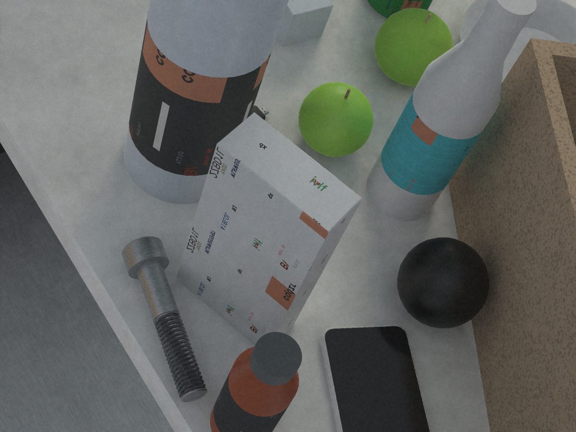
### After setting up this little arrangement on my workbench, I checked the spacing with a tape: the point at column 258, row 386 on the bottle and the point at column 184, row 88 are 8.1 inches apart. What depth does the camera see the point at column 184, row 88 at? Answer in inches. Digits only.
26.2

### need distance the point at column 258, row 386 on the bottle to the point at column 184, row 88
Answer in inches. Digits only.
8.1

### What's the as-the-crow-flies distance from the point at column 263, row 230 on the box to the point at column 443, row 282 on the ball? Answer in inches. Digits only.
6.5

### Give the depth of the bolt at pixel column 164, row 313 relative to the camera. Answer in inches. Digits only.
27.4

